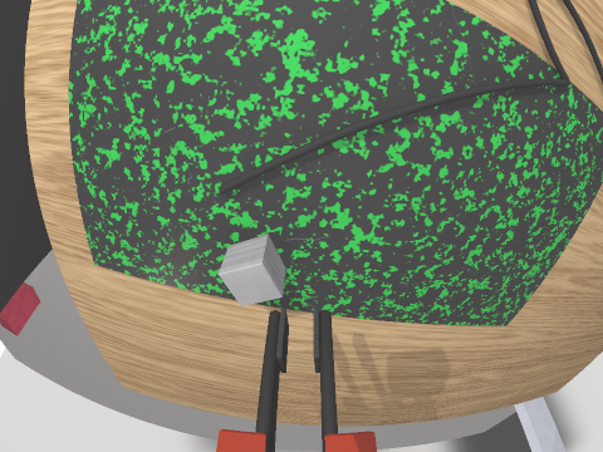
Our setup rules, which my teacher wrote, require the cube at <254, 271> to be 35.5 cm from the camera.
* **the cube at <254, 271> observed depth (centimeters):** 14
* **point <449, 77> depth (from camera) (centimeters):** 10.8
